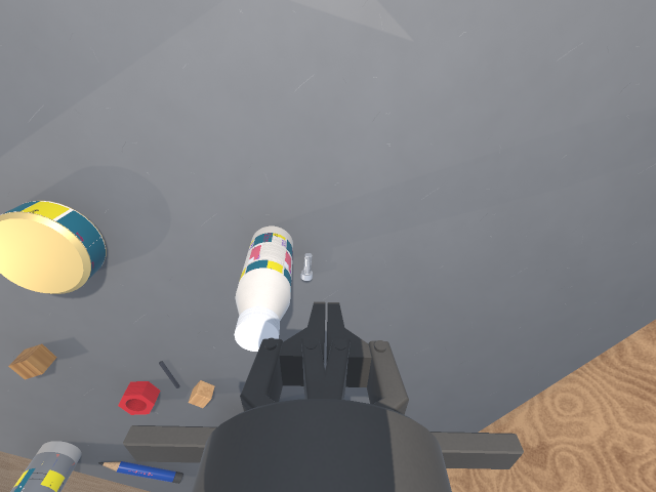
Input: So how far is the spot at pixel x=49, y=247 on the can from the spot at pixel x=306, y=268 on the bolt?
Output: 0.229m
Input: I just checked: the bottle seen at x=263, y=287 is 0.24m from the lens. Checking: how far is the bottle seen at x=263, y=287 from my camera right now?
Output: 0.24m
